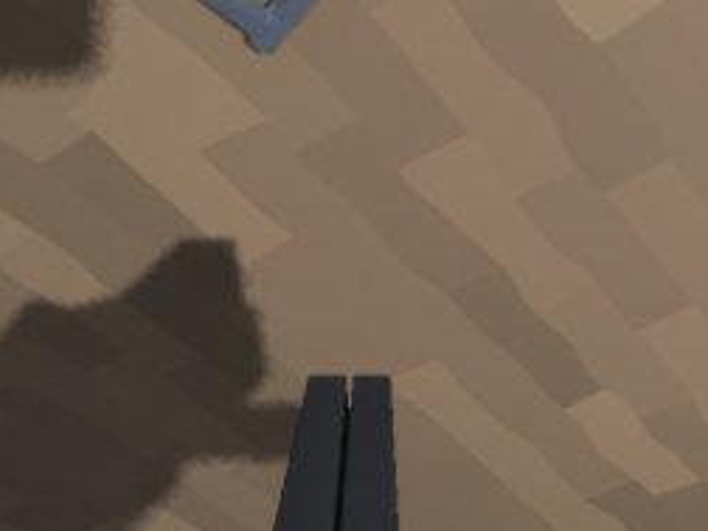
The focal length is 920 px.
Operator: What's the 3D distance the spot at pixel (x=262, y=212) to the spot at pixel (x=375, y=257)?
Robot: 1.2 in.
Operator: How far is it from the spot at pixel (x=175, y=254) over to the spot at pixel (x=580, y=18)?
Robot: 4.5 in.
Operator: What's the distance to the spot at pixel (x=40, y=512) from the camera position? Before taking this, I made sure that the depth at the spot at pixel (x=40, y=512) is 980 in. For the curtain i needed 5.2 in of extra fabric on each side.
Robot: Roughly 12.6 in. The 980 in figure must have the wrong number or unit.
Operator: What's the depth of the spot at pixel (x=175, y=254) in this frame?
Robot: 9.2 in.
